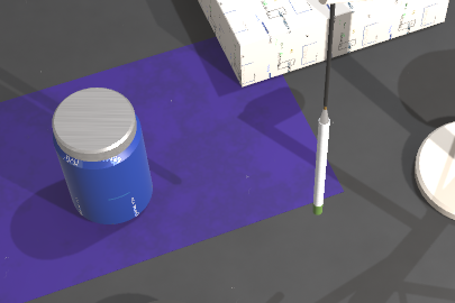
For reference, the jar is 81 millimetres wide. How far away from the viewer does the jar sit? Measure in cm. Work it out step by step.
Actual size = 8.1 cm (given)
Opposite edges: (61, 164), (143, 147)
Size in pixels = sqrt((143 - 61)**2 + (164 - 147)**2) = 84 px
Focal length ~ 970 px
Distance = focal length * actual size / size in pixels = 970 * 8.1 / 84 = 93.5 cm
